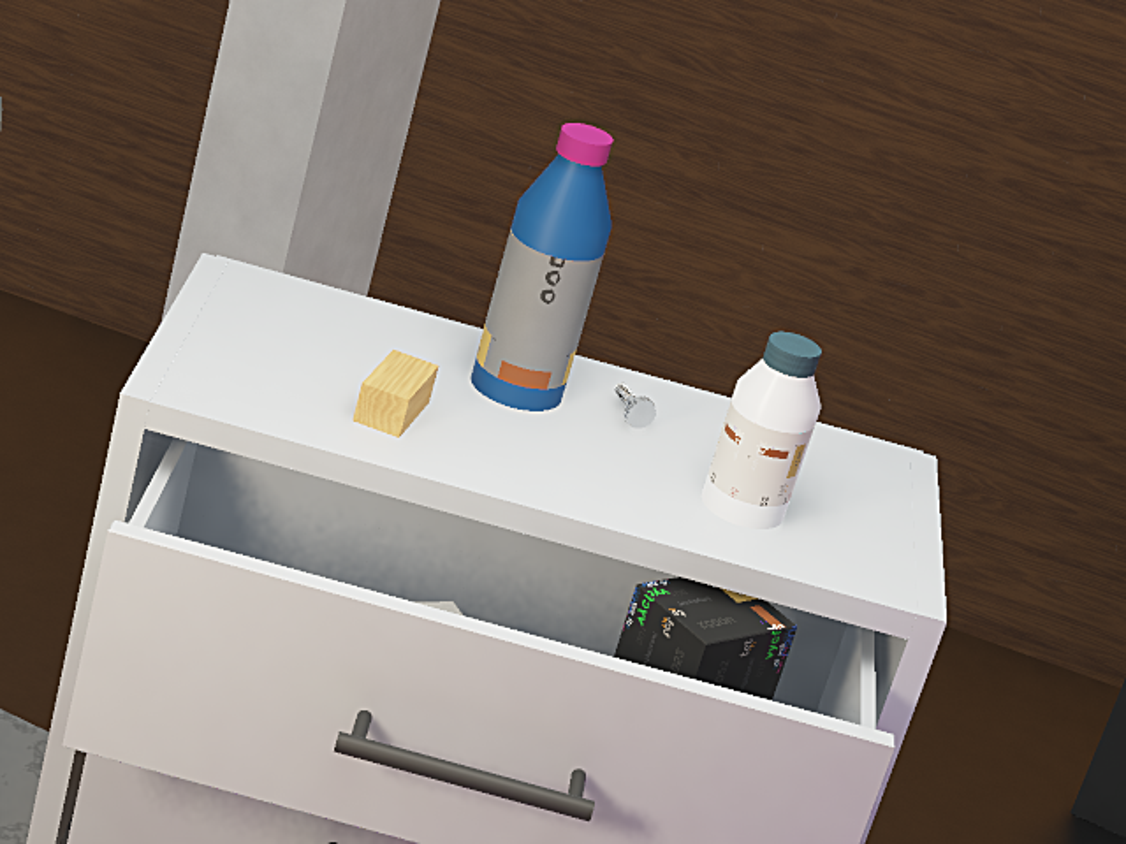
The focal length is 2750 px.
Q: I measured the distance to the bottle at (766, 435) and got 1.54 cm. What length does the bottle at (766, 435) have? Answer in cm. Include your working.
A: 1.54 cm can't be right, so I'll go by the picture.
Distance from the camera ~ 153.8 cm
Endpoints: (736, 522), (798, 337)
Size in pixels = sqrt((798 - 736)**2 + (522 - 337)**2) = 195 px
True size = distance from the camera * size in pixels / focal length = 153.8 * 195 / 2750 = 10.9 cm
